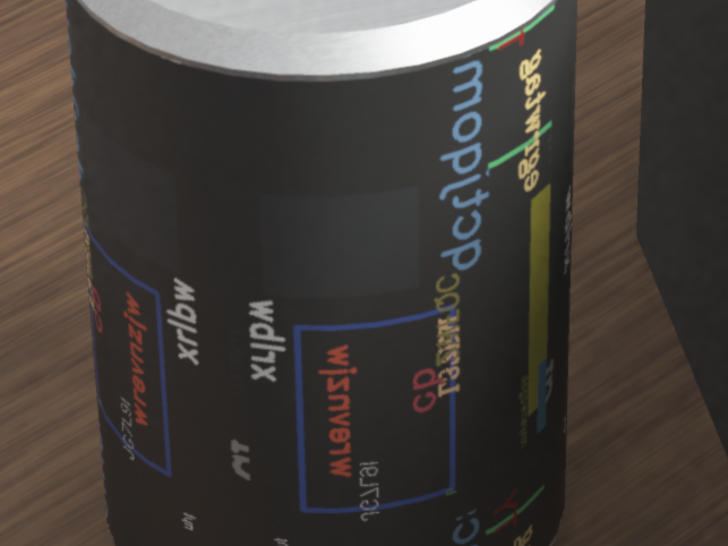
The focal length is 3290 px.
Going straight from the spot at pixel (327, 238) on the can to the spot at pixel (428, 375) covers 0.03 m.
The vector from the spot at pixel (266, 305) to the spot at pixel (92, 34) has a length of 0.05 m.
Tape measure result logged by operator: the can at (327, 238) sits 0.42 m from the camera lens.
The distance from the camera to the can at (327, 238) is 0.42 m.
